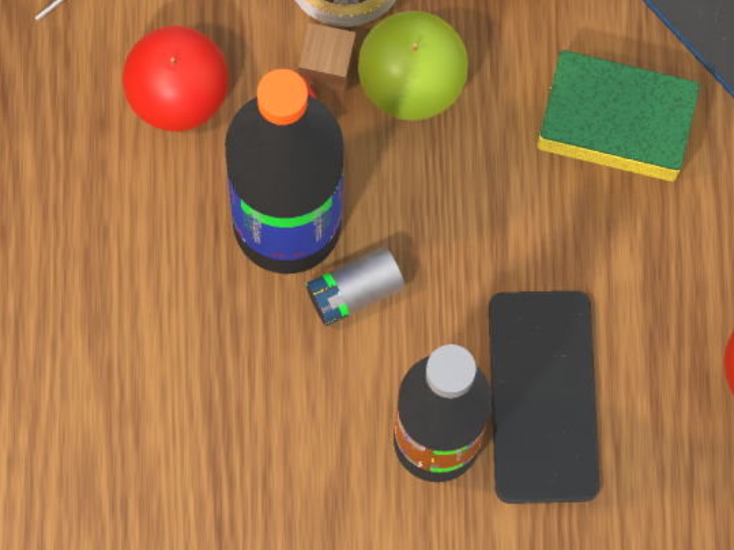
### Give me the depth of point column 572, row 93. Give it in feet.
6.9 ft.

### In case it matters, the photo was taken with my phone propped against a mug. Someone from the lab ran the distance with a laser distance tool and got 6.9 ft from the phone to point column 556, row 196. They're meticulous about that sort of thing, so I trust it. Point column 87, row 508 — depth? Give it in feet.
6.7 ft.

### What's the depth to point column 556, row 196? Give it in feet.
6.9 ft.

